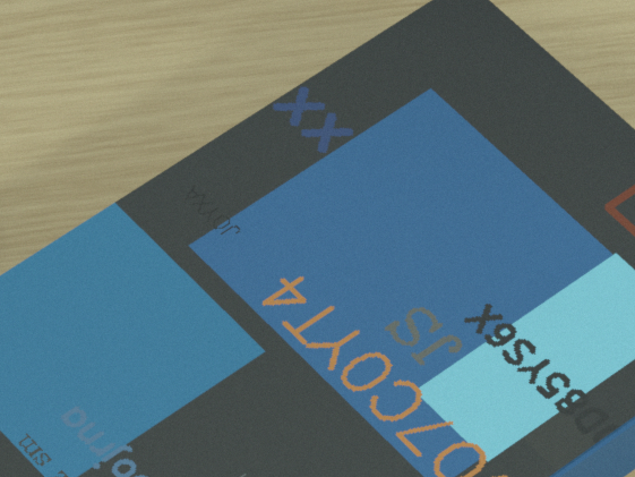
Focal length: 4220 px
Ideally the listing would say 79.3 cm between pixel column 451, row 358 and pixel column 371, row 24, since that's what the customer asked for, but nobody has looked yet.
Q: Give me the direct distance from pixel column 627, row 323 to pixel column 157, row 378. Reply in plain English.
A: They're about 10.2 cm apart.
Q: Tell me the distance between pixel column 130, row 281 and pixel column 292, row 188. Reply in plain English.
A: They're about 4.3 cm apart.
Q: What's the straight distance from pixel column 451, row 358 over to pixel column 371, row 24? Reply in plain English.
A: It comes to 11.3 cm.
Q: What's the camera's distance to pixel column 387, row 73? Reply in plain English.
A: Depth: 95.3 cm.
